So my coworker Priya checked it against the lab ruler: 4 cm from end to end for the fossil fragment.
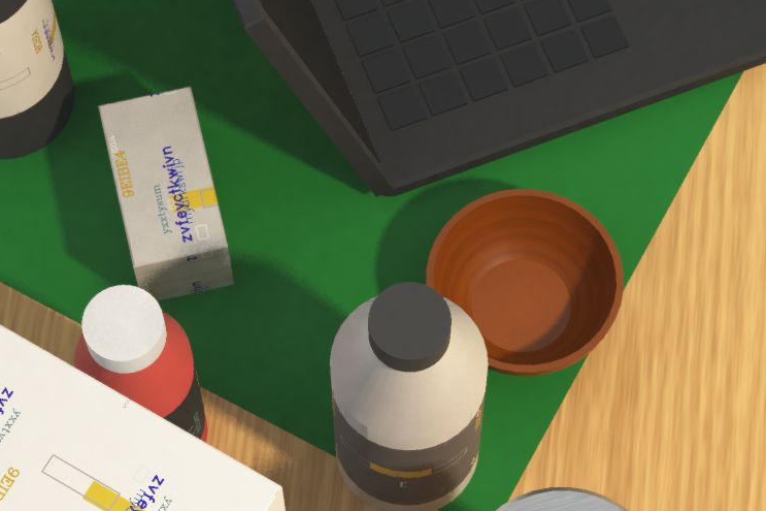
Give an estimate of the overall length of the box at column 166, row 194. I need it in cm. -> I'd put the box at column 166, row 194 at 8.4 centimetres.
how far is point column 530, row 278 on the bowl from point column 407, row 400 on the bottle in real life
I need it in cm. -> ~15.6 centimetres
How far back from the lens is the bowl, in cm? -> 103.4 centimetres.
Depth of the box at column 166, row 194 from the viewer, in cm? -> The depth is 100.5 centimetres.
